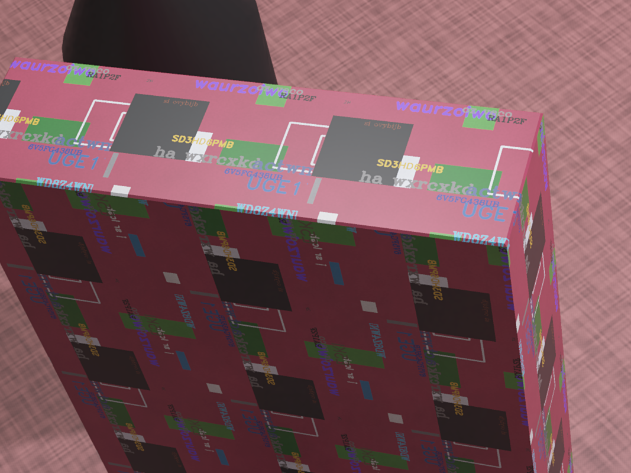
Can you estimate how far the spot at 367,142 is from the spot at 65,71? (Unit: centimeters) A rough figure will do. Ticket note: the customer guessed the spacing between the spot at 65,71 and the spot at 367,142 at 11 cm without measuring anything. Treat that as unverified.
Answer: 12 cm.
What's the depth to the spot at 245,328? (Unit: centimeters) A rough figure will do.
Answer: 63 cm.
